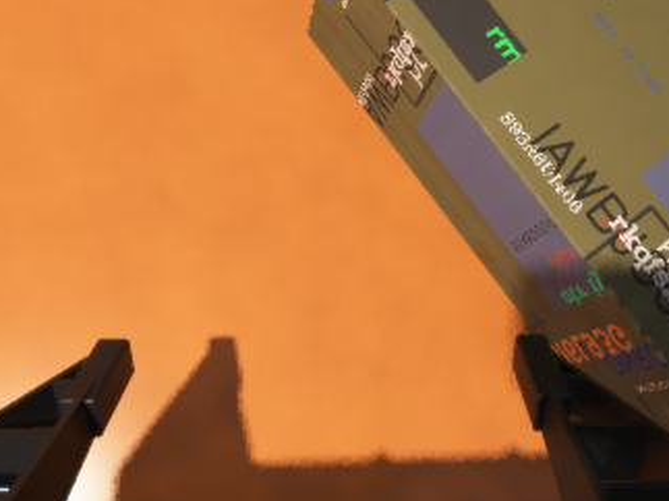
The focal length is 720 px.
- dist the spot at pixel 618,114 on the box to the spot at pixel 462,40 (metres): 0.055
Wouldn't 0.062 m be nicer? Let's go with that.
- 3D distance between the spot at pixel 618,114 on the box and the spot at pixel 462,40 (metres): 0.055
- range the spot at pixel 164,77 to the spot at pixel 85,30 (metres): 0.032
